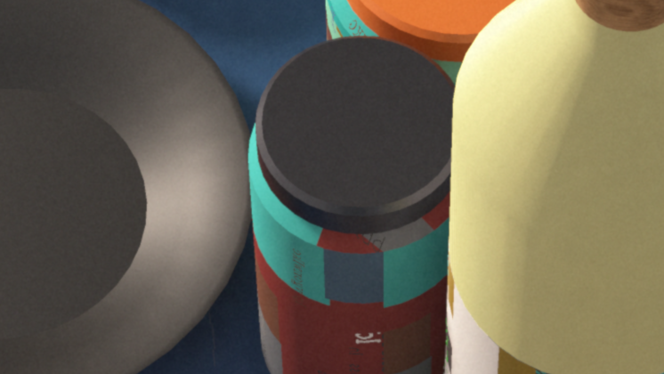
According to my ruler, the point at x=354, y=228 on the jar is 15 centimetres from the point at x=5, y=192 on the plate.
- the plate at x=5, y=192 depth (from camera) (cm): 90.1
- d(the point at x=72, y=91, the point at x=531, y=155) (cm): 25.2
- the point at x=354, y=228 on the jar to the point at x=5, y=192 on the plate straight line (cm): 15
